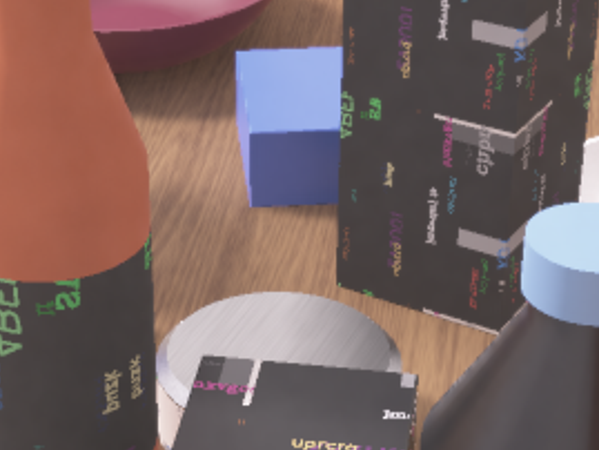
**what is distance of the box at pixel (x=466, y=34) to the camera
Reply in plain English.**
The distance from the camera to the box at pixel (x=466, y=34) is 0.637 m.

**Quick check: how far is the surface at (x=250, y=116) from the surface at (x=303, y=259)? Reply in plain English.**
From the surface at (x=250, y=116) to the surface at (x=303, y=259) it is 0.072 m.

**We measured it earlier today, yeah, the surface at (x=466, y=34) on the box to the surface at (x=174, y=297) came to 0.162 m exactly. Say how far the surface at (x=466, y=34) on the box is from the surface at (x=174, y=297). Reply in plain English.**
Taking depth into account, the surface at (x=466, y=34) on the box and the surface at (x=174, y=297) are 0.162 m apart.

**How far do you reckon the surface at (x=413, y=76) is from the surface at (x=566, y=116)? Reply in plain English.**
Between the surface at (x=413, y=76) and the surface at (x=566, y=116), the distance is 0.069 m.

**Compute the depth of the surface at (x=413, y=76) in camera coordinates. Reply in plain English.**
The z-distance from the camera to the surface at (x=413, y=76) is 0.658 m.

